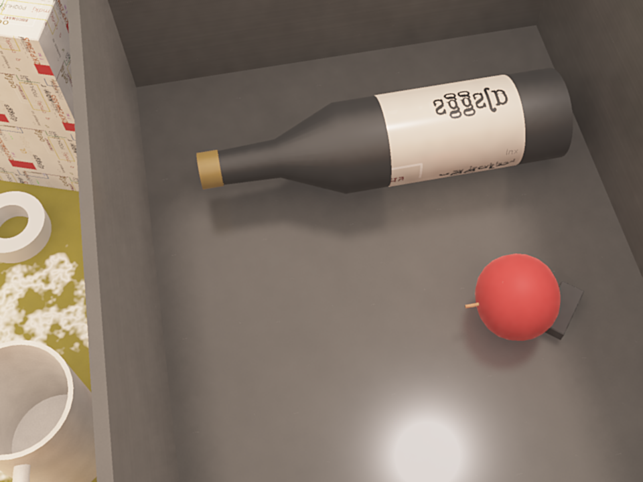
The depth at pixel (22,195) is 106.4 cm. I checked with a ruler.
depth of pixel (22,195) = 106.4 cm.
